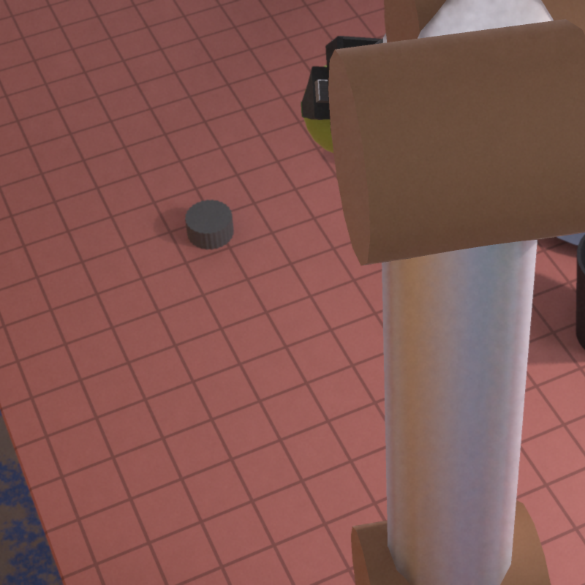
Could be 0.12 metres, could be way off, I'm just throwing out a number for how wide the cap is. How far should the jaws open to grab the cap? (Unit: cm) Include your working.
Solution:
Depth ≈ 120.7 cm
Edge pixels: (186, 227), (232, 221)
Size in pixels = sqrt((232 - 186)^2 + (227 - 221)^2) = 46 px
Focal length ≈ 1260 px
Real size = depth * size in pixels / focal length = 120.7 * 46 / 1260 = 4.4 cm
